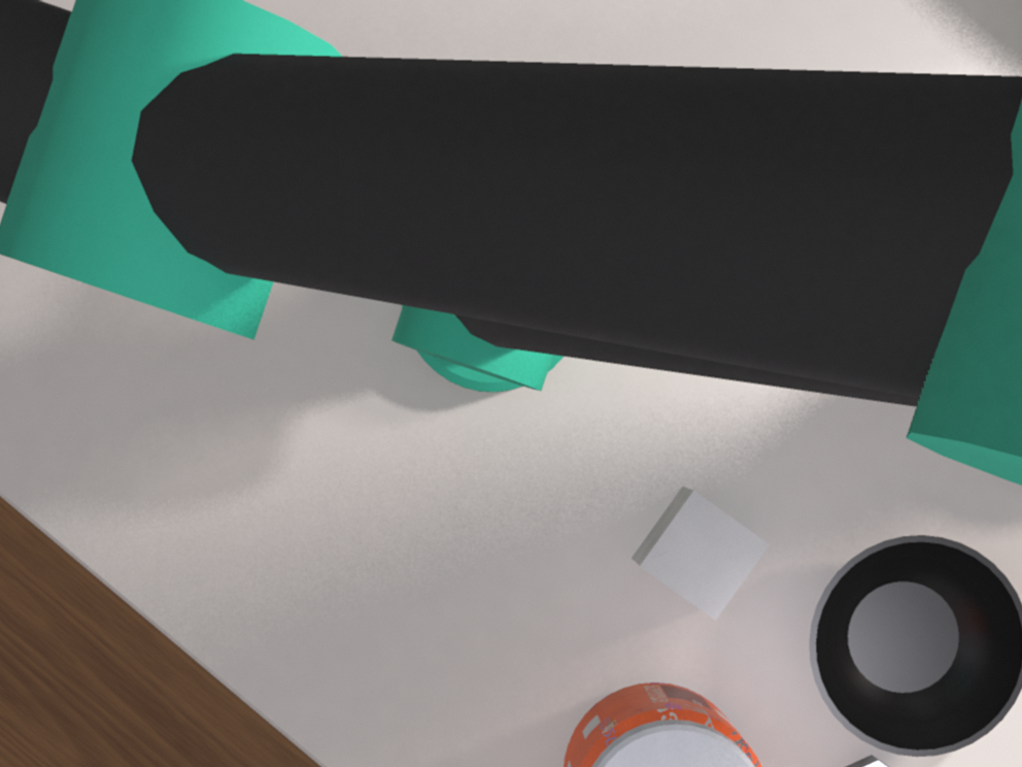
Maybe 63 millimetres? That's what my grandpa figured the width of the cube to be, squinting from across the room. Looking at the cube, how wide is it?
~46 millimetres.
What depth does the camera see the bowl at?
~777 millimetres.
